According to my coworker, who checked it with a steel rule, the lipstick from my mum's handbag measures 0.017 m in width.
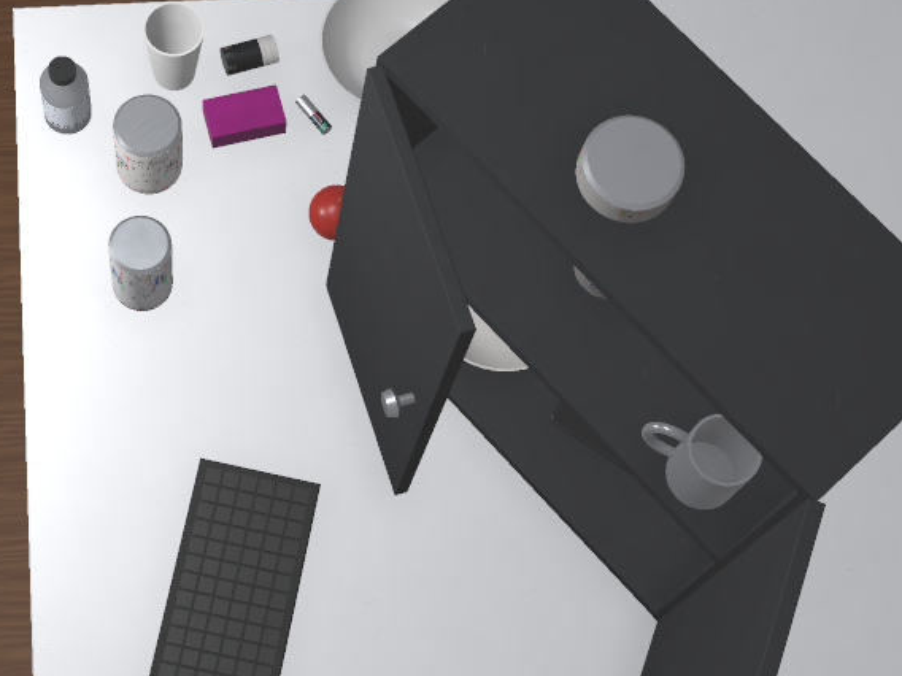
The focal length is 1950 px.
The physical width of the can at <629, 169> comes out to 0.08 m.
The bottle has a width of 0.05 m.
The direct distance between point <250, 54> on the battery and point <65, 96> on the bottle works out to 0.22 m.
